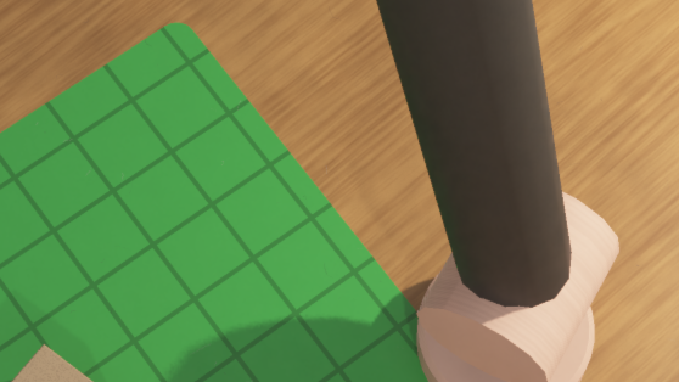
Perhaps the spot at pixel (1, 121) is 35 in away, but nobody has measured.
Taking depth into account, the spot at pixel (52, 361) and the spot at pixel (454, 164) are 14.3 in apart.
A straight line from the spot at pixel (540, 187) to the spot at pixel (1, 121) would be 18.6 in long.
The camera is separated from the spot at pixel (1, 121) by 47.5 in.
